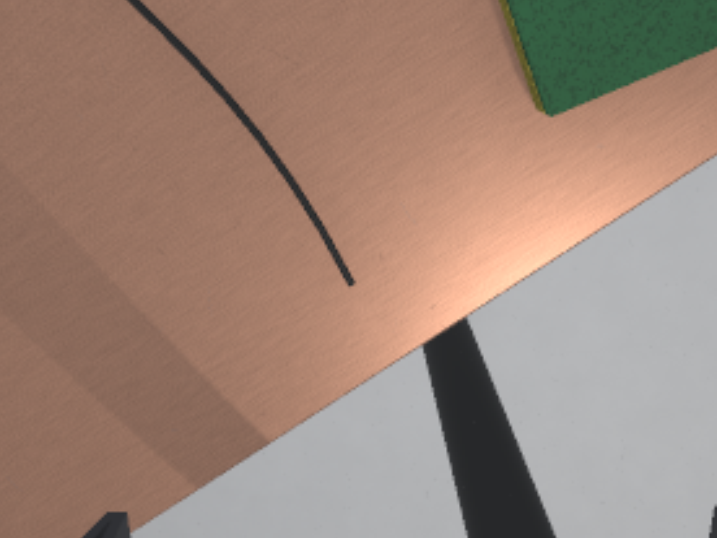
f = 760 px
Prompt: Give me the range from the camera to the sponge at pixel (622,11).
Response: 39 cm

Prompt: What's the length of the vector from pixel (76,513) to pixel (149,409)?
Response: 10 cm

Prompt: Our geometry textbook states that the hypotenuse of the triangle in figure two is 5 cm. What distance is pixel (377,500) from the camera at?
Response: 150 cm

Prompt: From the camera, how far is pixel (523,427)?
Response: 146 cm

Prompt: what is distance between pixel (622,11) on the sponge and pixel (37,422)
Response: 42 cm

